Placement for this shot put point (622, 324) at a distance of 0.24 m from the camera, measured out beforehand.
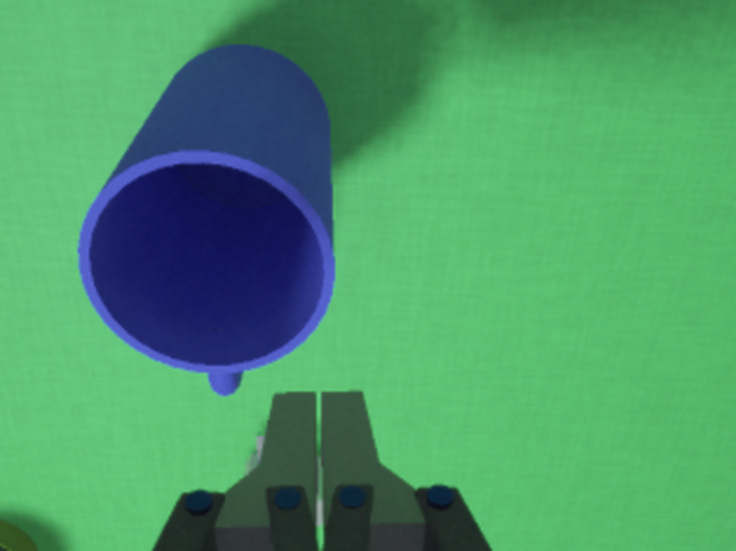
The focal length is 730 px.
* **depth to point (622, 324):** 0.24 m
